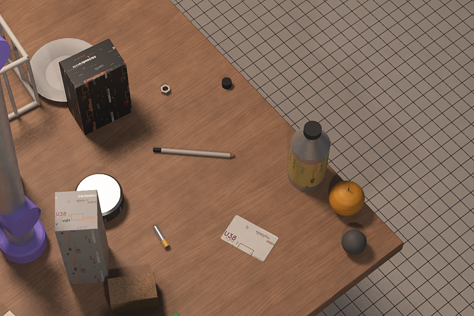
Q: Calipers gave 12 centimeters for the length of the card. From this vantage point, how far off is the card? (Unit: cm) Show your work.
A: Physical size = 12.0 cm (from the question)
Opposite edges: (228, 226), (271, 250)
Apparent size = sqrt((271 - 228)^2 + (250 - 226)^2) = 49 px
Focal length ≈ 1140 px
Depth = focal length * physical size / apparent size = 1140 * 12.0 / 49 = 279.2 cm
